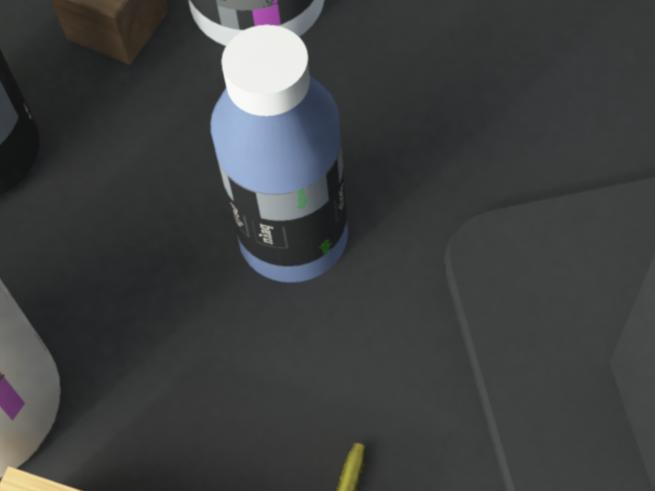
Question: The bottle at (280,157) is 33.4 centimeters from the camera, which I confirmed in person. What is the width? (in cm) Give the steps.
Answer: Depth = 33.4 cm (as stated)
Edge pixels: (220, 167), (340, 139)
Size in the image = sqrt((340 - 220)^2 + (167 - 139)^2) = 123 px
Focal length: about 1160 px
Real size = depth * size in the image / focal length = 33.4 * 123 / 1160 = 3.5 cm
